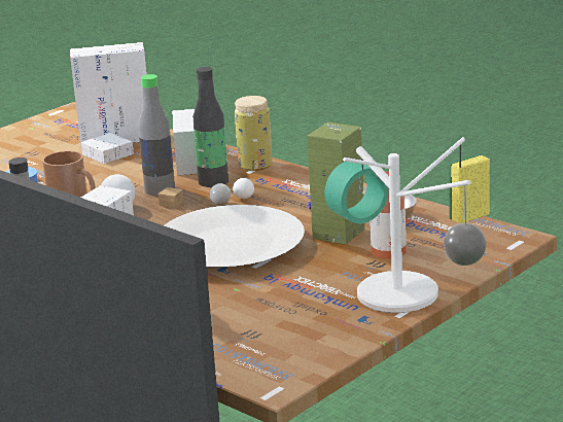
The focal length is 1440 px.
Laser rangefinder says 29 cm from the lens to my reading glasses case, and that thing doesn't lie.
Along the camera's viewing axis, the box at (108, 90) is 300 cm out.
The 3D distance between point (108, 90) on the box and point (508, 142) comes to 258 cm.
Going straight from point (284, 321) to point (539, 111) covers 350 cm.
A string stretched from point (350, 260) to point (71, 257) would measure 62 cm.
